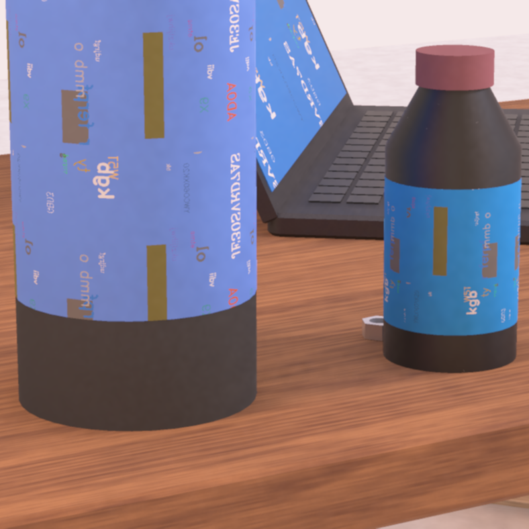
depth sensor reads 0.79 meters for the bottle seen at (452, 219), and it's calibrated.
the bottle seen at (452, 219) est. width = 0.052 meters
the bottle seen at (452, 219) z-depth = 0.79 meters
